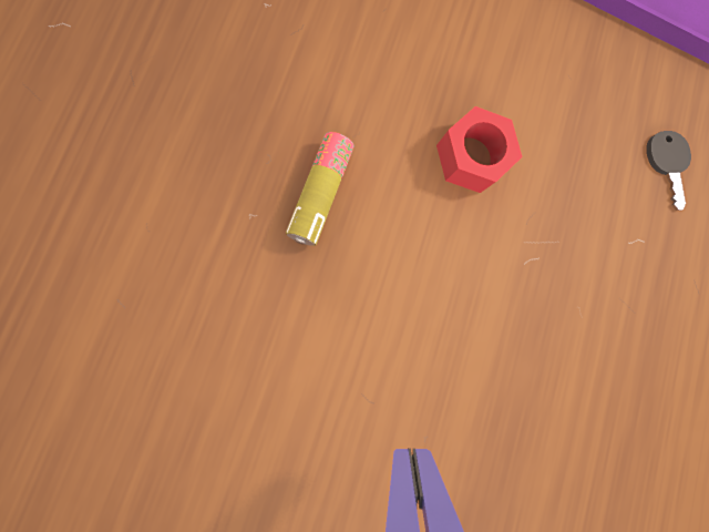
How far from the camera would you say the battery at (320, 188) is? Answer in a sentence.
It's about 18.5 centimetres away.

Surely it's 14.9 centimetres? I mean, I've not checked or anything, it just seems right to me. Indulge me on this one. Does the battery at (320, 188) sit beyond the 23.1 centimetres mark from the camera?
No

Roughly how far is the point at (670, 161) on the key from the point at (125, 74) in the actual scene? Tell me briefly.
Approximately 27.4 centimetres.

